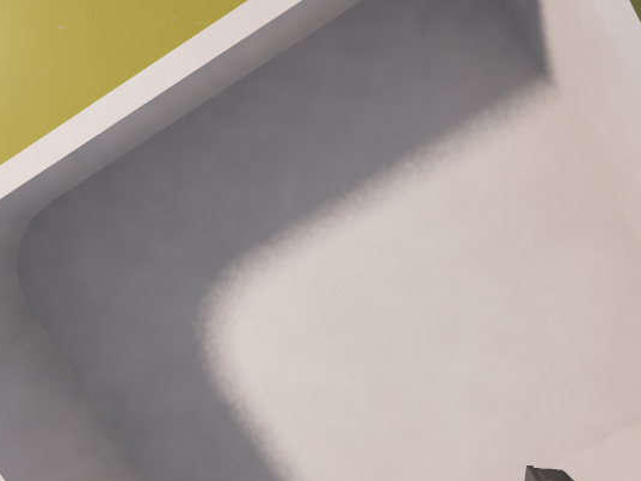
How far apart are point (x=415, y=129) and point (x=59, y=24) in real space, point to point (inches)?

5.5

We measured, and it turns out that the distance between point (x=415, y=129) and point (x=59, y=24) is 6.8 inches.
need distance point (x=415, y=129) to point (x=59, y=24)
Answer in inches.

6.8

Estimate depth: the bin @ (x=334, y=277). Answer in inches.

13.3

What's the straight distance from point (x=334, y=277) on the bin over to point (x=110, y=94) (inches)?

5.7

